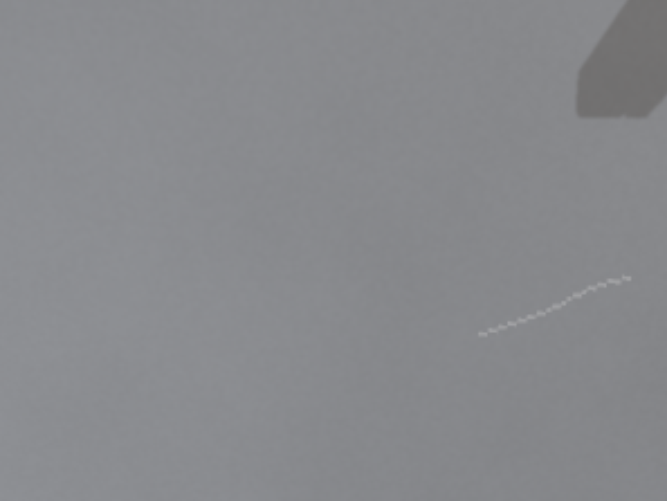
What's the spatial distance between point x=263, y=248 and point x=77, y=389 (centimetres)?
2.4 centimeters.

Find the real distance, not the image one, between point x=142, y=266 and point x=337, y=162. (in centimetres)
2.1 centimeters.

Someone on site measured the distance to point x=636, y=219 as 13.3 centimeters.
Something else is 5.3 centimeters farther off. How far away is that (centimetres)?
18.6 centimeters.

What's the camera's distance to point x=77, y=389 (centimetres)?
13.7 centimeters.

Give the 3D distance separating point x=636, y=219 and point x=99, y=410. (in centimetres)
5.6 centimeters.

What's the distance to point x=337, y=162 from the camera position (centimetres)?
13 centimeters.

